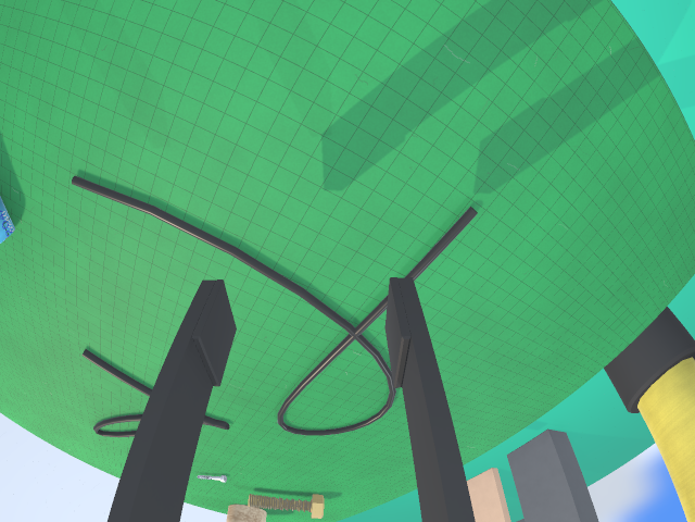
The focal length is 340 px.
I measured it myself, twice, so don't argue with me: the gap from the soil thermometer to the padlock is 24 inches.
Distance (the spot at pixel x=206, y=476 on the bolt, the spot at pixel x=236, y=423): 5.4 inches
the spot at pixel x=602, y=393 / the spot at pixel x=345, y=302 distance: 77.8 inches
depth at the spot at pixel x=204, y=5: 3.2 inches
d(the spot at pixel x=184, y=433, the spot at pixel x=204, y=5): 4.8 inches
